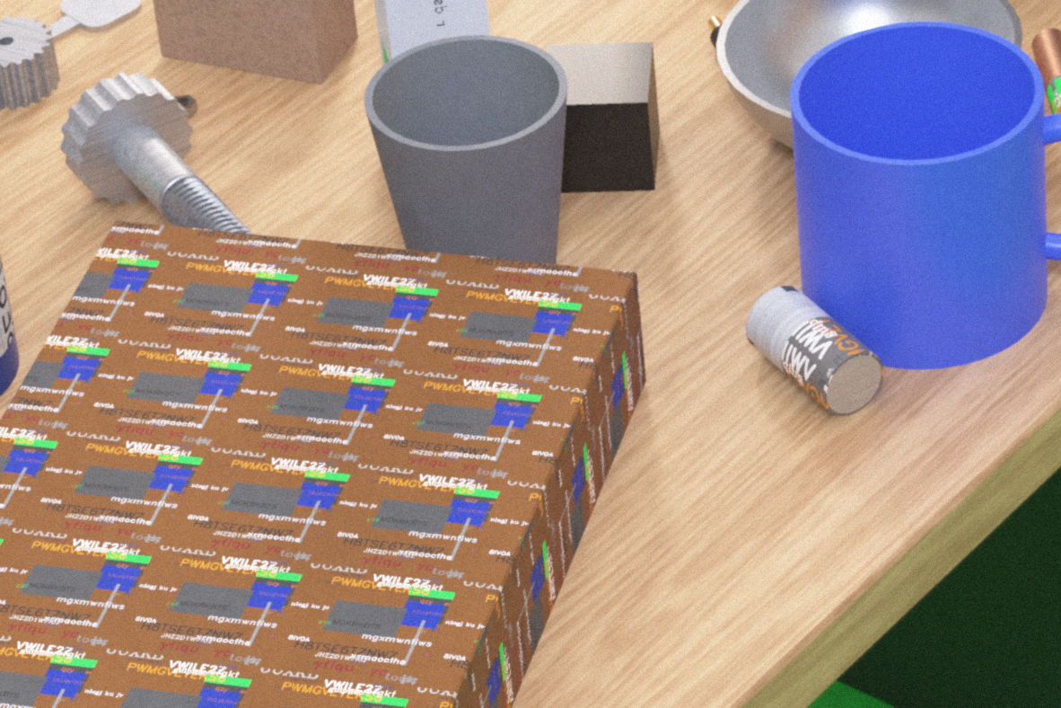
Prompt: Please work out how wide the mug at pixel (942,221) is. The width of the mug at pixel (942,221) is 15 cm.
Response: It's 15 cm.

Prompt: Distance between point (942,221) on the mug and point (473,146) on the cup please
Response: Straight line: 21 cm.

